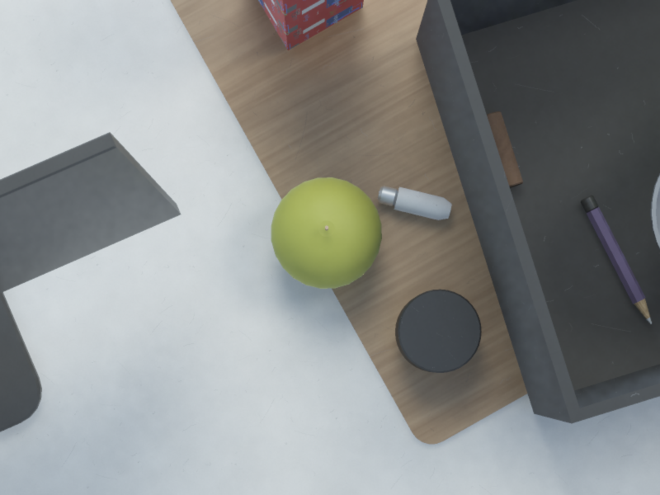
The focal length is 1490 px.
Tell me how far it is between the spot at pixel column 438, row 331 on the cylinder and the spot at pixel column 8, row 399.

~32.6 centimeters

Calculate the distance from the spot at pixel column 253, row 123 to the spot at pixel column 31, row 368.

~25 centimeters

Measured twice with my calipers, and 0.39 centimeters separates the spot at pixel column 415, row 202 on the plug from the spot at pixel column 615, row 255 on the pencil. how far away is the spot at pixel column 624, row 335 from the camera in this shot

~113.1 centimeters

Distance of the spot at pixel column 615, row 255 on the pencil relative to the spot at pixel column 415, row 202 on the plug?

About 15.6 centimeters, going by the photo. Is 0.39 centimeters a typo?

